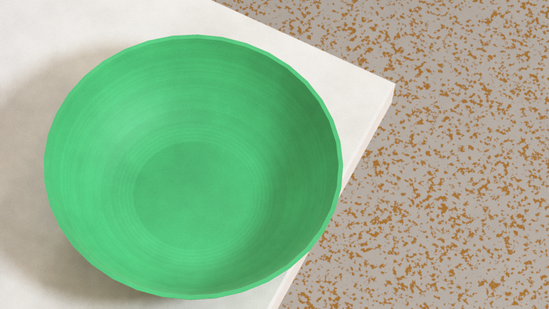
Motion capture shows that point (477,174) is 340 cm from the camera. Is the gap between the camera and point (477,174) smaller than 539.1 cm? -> yep
